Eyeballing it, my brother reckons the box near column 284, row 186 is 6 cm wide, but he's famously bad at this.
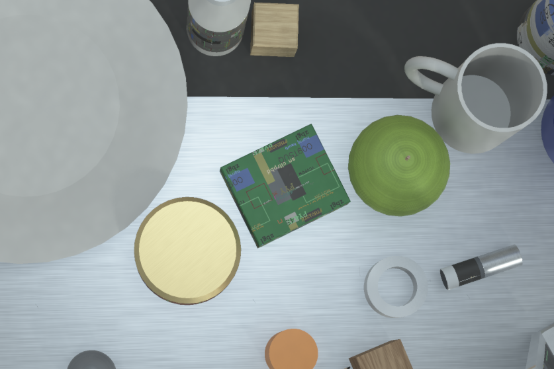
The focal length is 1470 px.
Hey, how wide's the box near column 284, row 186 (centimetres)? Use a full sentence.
The true width of the box near column 284, row 186 is 8 cm.
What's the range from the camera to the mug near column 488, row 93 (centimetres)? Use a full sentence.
The range from the camera to the mug near column 488, row 93 is 123 cm.
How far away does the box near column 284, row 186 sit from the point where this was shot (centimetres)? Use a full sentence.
The depth of the box near column 284, row 186 is 119 cm.
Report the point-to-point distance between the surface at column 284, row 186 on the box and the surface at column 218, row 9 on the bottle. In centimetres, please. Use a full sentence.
Measured point to point, the surface at column 284, row 186 on the box and the surface at column 218, row 9 on the bottle are 17 cm apart.
